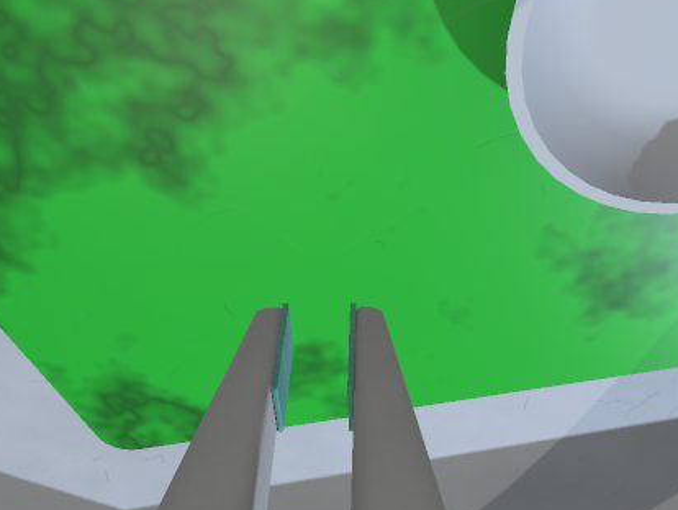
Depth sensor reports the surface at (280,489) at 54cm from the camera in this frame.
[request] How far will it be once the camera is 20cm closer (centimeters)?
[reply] 34cm.
